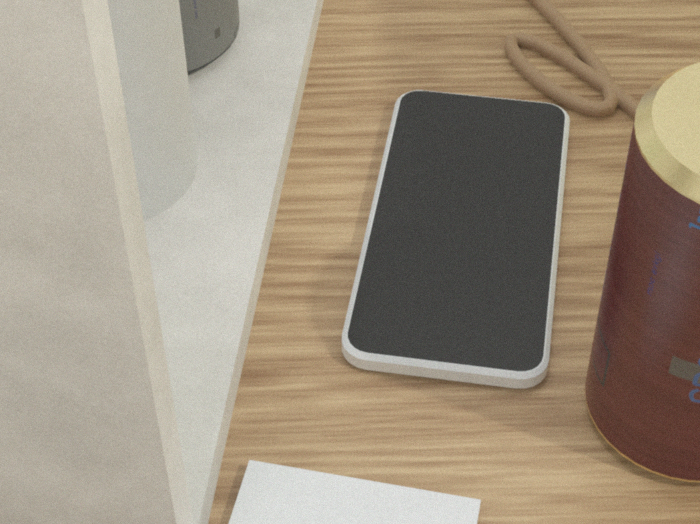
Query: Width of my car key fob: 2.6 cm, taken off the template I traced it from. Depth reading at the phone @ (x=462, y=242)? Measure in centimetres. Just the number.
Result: 48.7
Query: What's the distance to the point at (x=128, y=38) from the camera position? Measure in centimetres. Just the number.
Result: 43.3
